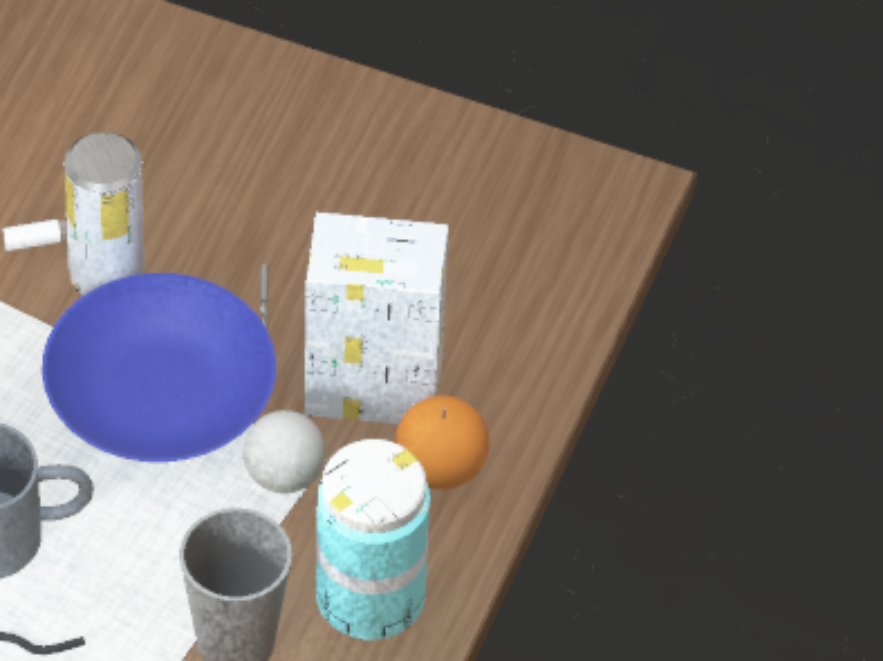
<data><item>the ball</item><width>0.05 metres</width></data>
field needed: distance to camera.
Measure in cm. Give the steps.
Physical size: about 5.0 cm, as given
Edge pixels: (245, 451), (323, 451)
Size in the image = 323 - 245 = 78 px
Focal length: about 5570 px
Depth = focal length * physical size / size in the image = 5570 * 5.0 / 78 = 357.1 cm
